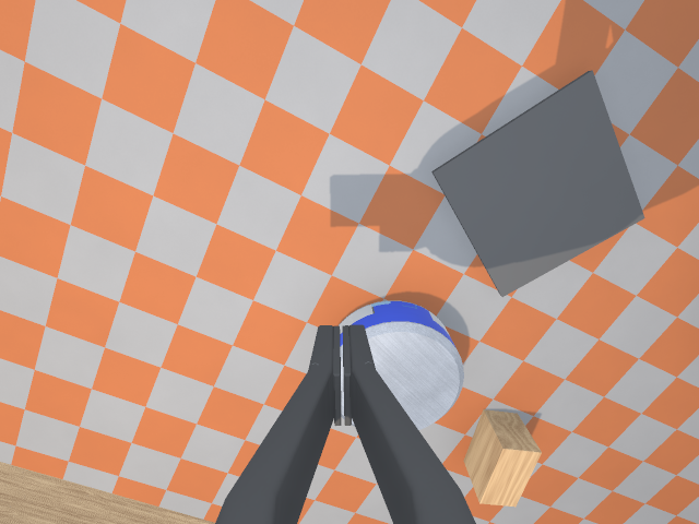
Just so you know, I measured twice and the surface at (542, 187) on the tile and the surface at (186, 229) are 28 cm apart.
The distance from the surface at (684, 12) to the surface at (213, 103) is 33 cm.
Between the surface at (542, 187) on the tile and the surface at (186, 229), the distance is 28 cm.
